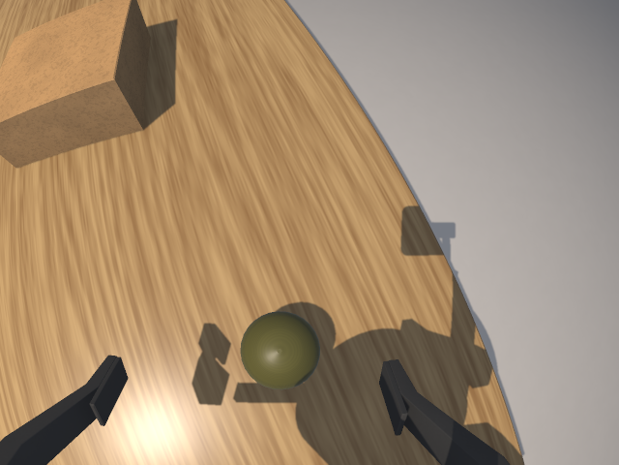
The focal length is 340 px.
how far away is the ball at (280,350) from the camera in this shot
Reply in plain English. I'd estimate 0.145 metres.
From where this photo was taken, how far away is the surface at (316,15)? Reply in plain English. 1.185 metres or so.
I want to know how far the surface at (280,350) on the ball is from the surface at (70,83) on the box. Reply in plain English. Approximately 0.207 metres.
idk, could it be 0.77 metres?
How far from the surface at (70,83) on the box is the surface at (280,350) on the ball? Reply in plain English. 0.207 metres or so.
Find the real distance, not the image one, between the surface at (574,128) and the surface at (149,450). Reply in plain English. Roughly 1.661 metres in a straight line.
